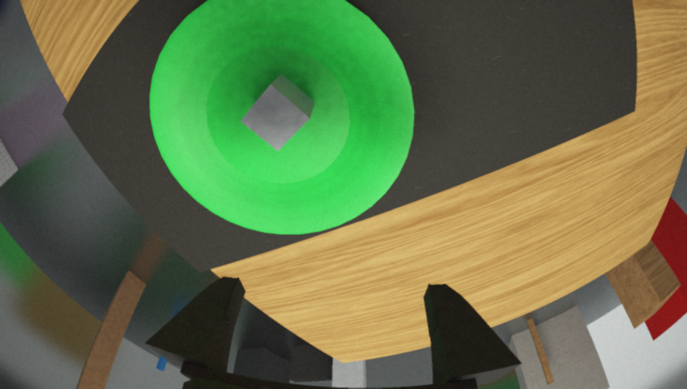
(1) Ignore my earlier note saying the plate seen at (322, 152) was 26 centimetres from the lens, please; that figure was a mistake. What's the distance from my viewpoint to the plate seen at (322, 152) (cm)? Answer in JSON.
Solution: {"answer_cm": 18.9}
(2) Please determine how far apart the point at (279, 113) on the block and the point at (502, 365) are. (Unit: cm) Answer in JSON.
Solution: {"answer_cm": 15.8}
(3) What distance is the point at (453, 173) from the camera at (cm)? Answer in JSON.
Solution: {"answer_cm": 20.4}
